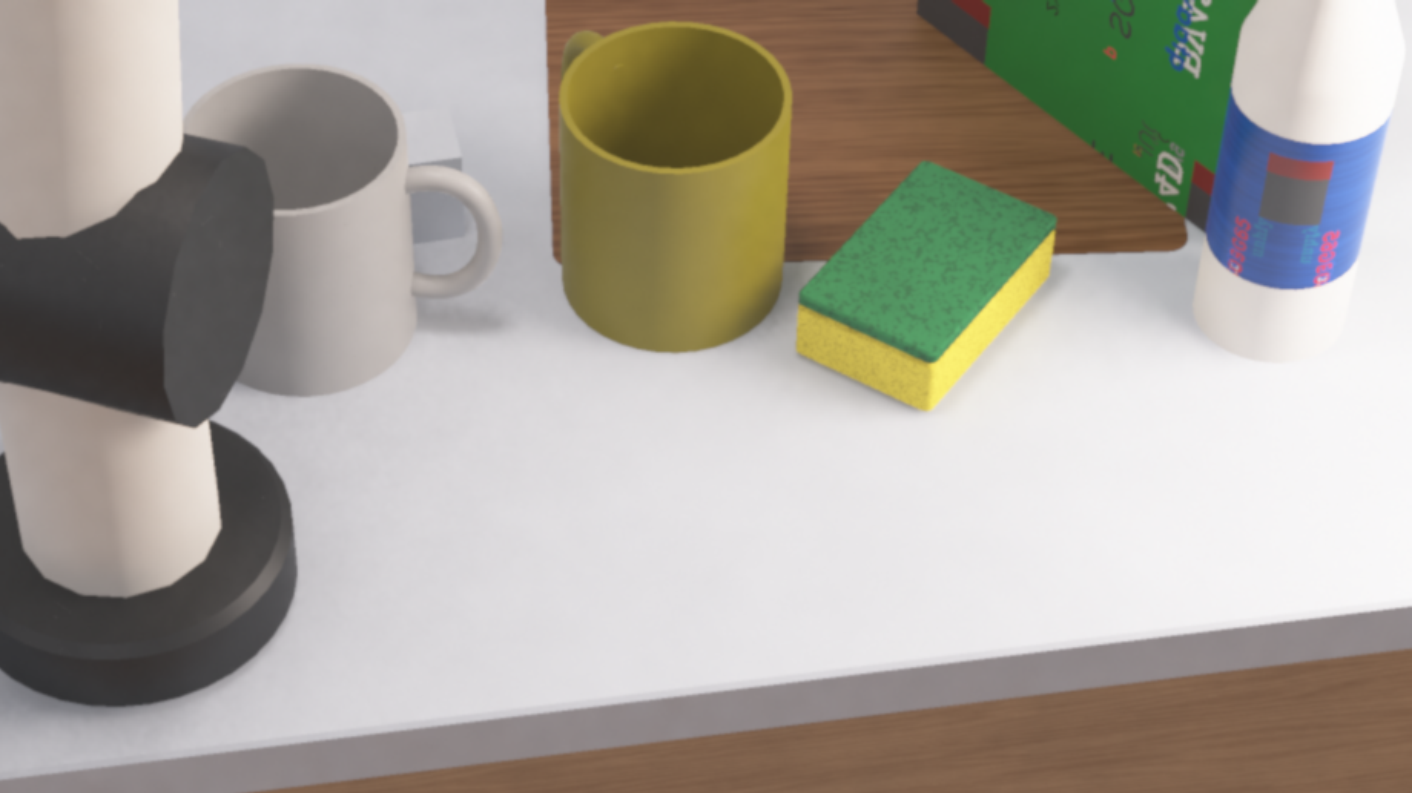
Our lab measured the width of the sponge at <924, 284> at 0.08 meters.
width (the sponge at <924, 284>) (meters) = 0.08
